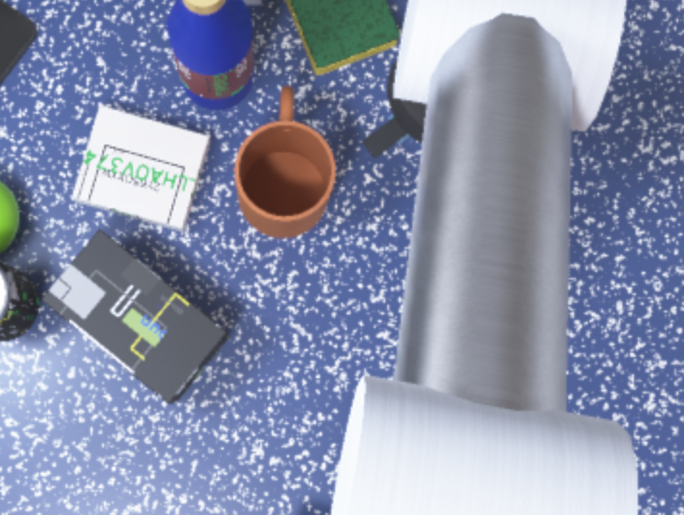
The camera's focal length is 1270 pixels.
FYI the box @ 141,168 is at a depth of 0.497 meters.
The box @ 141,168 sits 0.497 meters from the camera.
